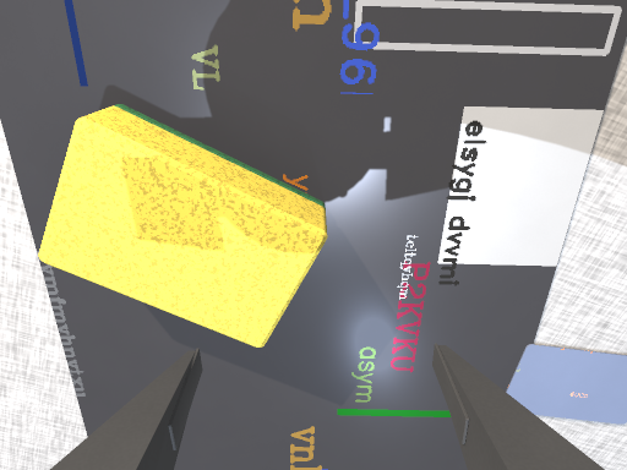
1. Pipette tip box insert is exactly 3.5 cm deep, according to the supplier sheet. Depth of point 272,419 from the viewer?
28.1 cm
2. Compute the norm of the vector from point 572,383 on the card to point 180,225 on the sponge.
25.1 cm
